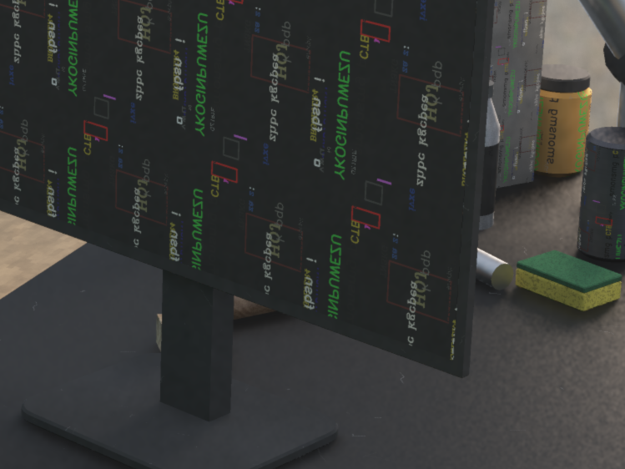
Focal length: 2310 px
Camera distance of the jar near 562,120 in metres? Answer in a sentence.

The camera sees the jar near 562,120 at a depth of 2.49 meters.

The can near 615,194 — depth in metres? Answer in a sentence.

The depth at the can near 615,194 is 2.24 meters.

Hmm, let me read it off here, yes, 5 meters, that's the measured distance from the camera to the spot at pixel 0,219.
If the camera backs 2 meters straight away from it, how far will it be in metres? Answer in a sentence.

That would be 7 meters.

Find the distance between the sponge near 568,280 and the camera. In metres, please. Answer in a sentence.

Measured from the camera, the sponge near 568,280 is 2.13 meters away.

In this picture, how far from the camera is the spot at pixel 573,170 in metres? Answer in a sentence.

The camera is separated from the spot at pixel 573,170 by 2.49 meters.

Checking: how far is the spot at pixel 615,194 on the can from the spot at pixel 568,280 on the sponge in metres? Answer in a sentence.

The vector from the spot at pixel 615,194 on the can to the spot at pixel 568,280 on the sponge has a length of 0.14 meters.

